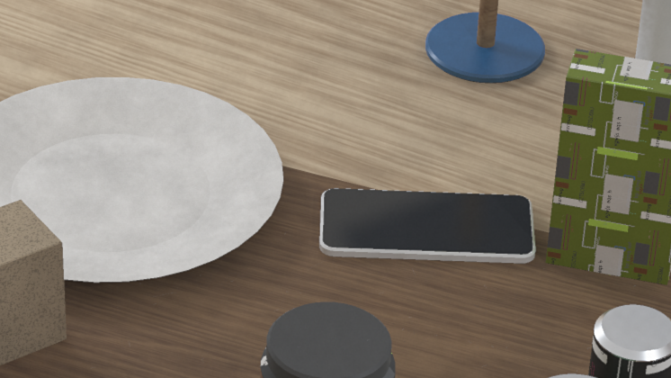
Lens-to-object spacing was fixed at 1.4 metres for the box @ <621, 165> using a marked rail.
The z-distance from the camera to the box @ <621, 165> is 1.4 metres.
